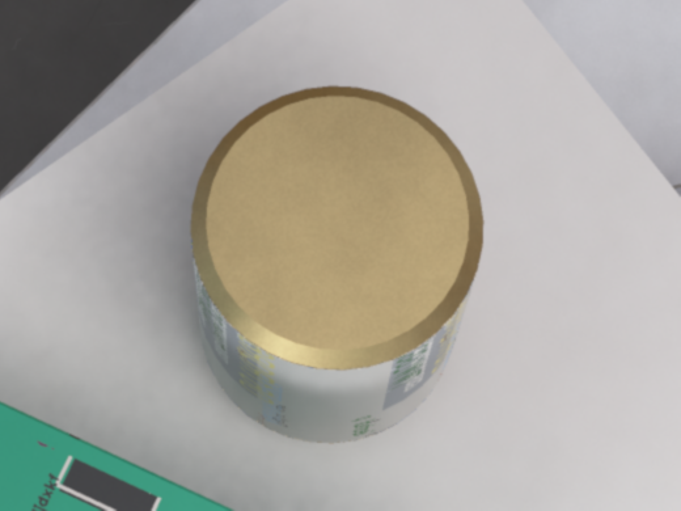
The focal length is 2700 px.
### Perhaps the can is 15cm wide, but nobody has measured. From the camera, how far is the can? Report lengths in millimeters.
673 millimeters

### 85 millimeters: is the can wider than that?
no

